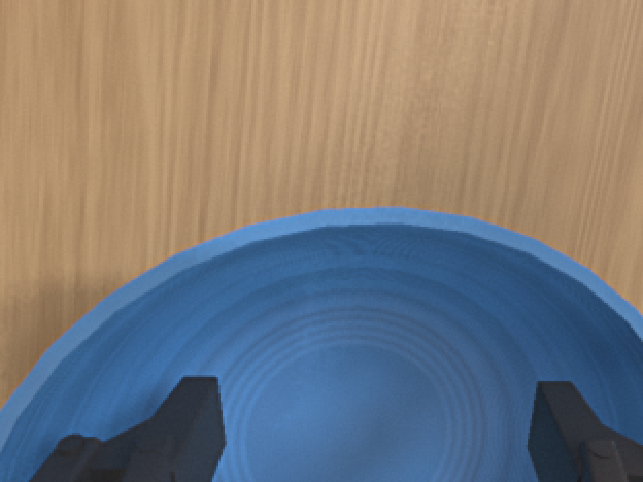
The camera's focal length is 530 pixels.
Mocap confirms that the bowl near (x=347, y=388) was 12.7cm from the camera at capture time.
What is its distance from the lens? 12.7cm
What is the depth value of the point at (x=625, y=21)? 11.8cm
